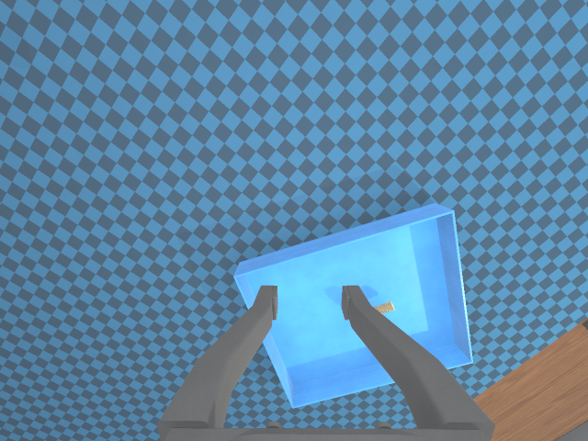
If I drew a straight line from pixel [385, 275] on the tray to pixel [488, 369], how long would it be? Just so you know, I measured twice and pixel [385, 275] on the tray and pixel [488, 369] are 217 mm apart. 217 mm.
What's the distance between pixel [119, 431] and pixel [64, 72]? 460 mm.
